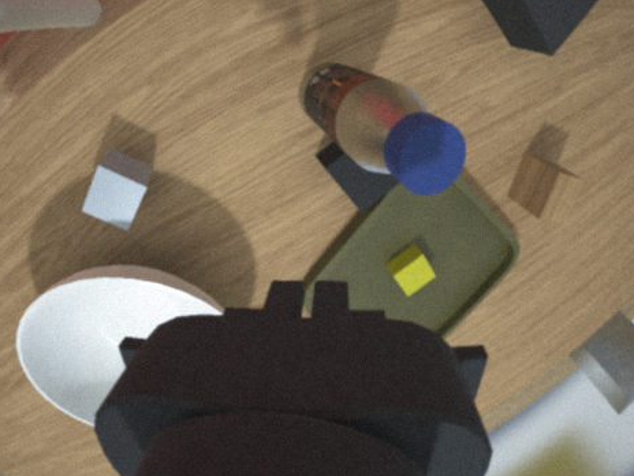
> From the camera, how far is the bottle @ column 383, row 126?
Somewhere near 5.4 in.
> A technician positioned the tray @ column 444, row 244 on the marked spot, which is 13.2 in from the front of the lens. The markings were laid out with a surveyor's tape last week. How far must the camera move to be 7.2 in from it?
That comes to 6 in.
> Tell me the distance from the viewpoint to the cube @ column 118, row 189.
Depth: 7.7 in.
